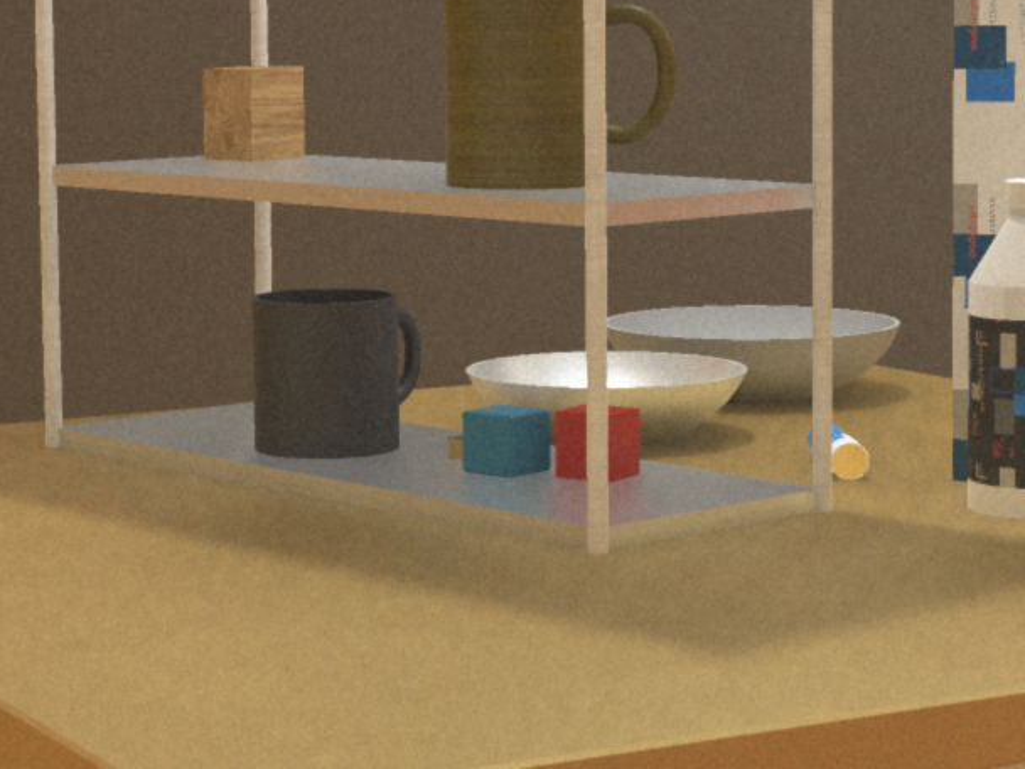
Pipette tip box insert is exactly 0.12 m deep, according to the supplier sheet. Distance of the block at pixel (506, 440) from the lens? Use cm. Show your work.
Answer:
True size ≈ 4.5 cm
Edge pixels: (462, 440), (548, 440)
Size in pixels = 548 − 462 = 86 px
Focal length ≈ 3030 px
Distance from the camera = focal length × true size ÷ size in pixels = 3030 × 4.5 ÷ 86 = 158.5 cm
